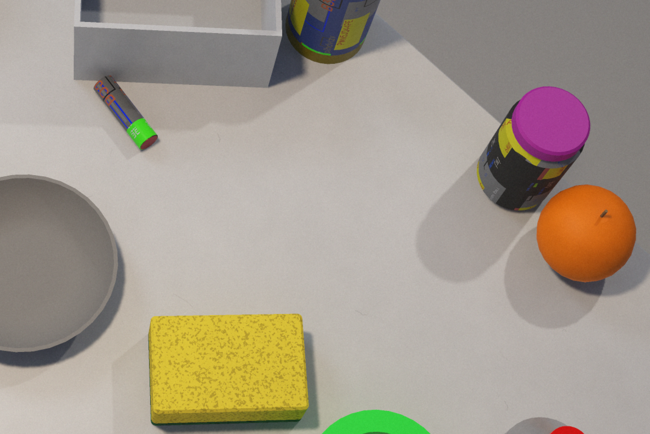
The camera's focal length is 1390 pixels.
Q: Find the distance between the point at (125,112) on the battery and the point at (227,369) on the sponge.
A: roughly 23.2 centimetres
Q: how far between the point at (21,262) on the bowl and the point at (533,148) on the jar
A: roughly 40 centimetres
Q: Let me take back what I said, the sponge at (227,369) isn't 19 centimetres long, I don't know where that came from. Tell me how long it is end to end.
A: roughly 11.6 centimetres
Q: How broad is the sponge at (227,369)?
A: roughly 8 centimetres
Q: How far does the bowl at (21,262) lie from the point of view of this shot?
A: roughly 106.9 centimetres
